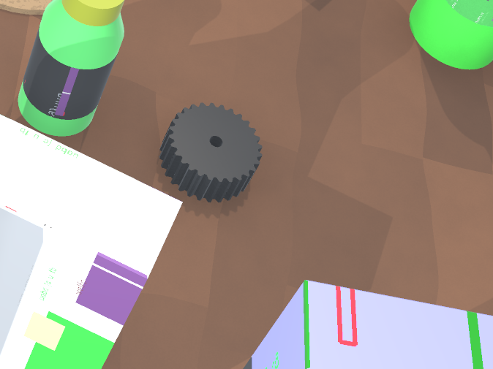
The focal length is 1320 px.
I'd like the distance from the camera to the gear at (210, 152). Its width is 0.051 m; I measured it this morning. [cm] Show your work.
True span = 5.1 cm (as stated)
Edge pixels: (166, 131), (253, 174)
Span in pixels = √((253 − 166)² + (174 − 131)²) = 97 px
Depth = focal length × true span / span in pixels = 1320 × 5.1 / 97 = 69.4 cm
